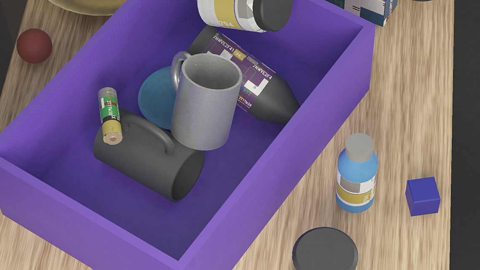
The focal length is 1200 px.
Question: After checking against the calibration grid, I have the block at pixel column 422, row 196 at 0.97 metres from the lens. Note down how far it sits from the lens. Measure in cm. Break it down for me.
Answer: Distance ≈ 97.0 cm (given)
No estimate is needed, so the answer is 97.0 cm.
